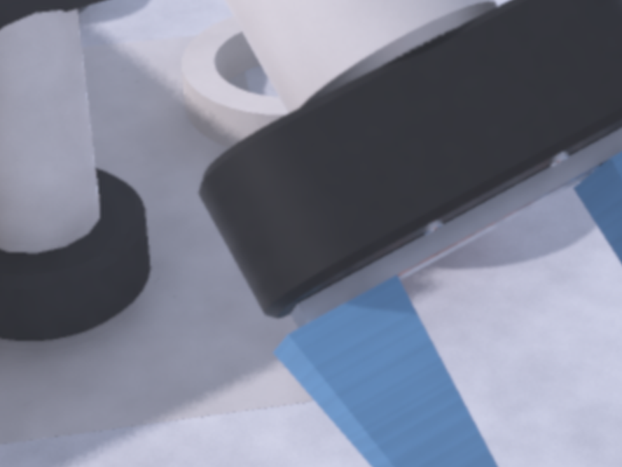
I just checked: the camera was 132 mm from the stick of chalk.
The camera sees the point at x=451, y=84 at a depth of 396 mm.
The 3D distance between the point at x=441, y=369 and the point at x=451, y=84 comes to 64 mm.
